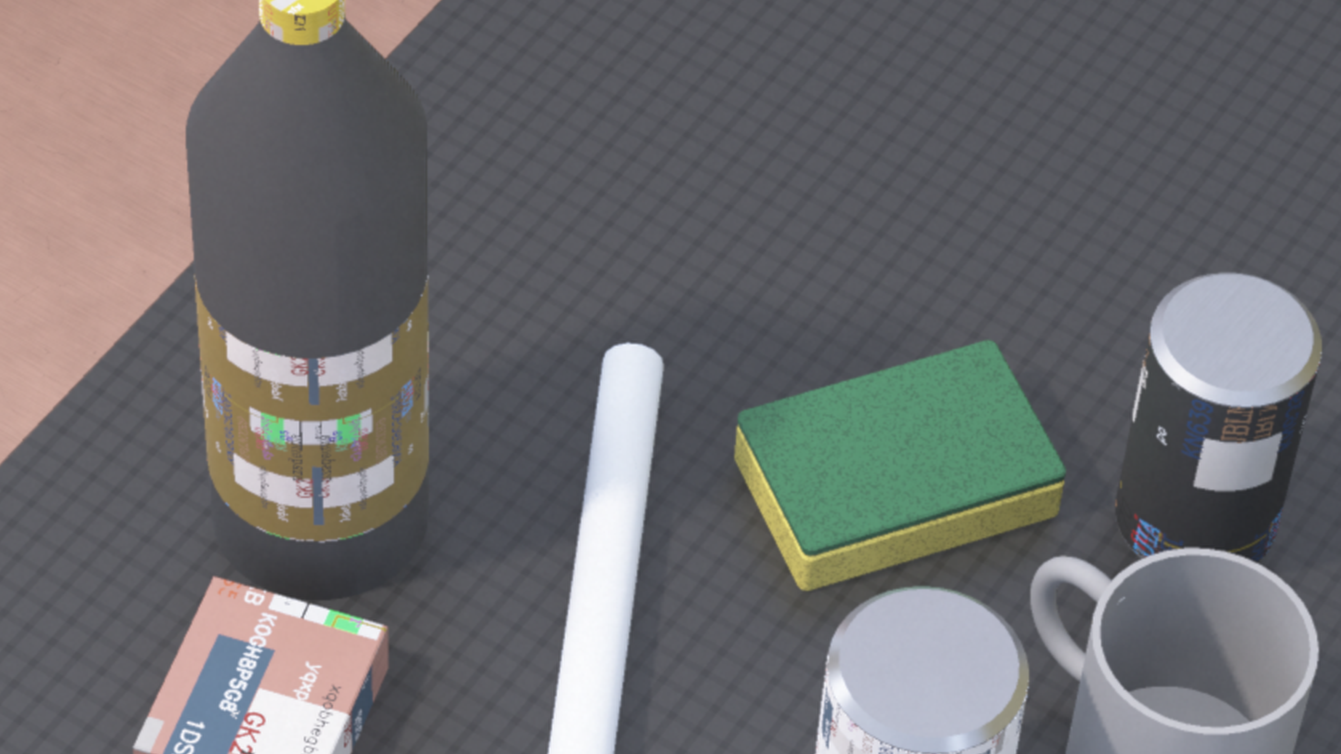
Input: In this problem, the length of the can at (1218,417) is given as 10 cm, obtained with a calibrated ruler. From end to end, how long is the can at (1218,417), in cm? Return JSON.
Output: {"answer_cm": 10}
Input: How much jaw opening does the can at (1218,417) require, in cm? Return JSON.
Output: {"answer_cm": 6}
